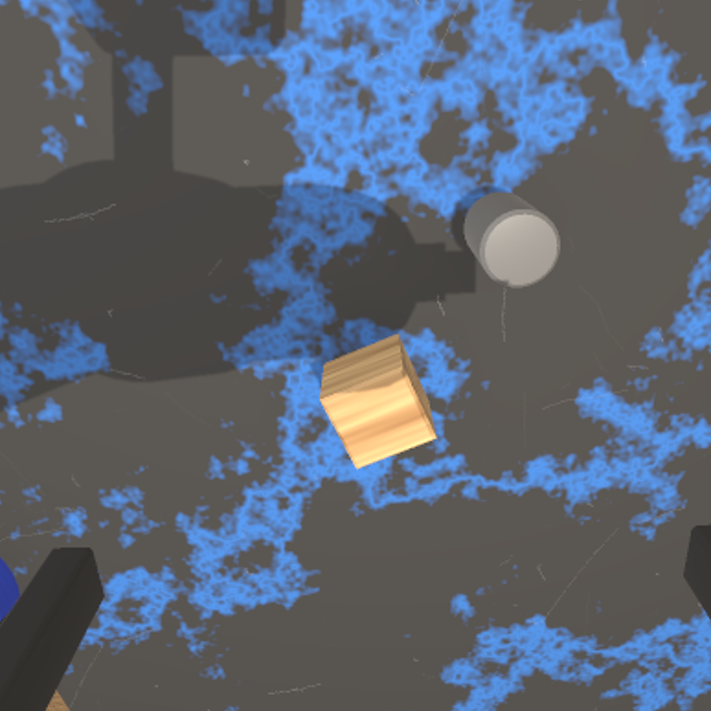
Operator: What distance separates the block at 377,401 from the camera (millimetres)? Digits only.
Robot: 230
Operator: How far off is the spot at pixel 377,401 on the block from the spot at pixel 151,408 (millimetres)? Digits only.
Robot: 105
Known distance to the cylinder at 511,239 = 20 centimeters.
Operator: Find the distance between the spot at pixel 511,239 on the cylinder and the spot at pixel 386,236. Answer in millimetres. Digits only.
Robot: 55
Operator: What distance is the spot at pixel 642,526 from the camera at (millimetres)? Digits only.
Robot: 296
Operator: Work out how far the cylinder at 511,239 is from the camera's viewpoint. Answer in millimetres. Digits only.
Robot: 200
